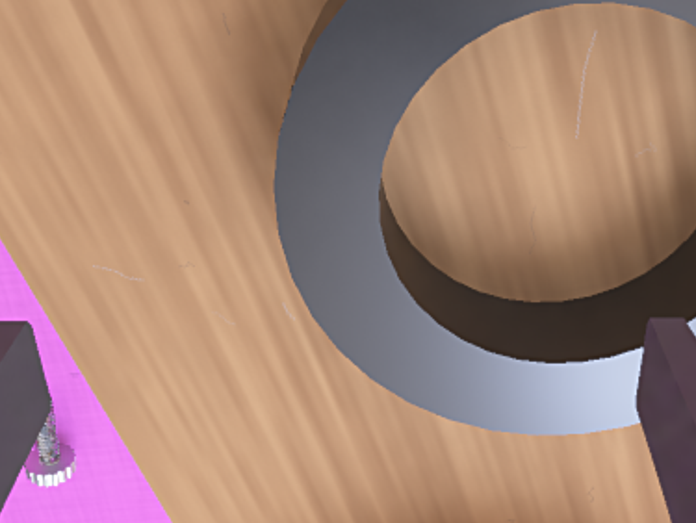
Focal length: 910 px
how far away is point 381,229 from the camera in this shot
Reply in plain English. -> That's 0.176 m.
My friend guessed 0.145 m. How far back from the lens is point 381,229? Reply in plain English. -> Approximately 0.176 m.
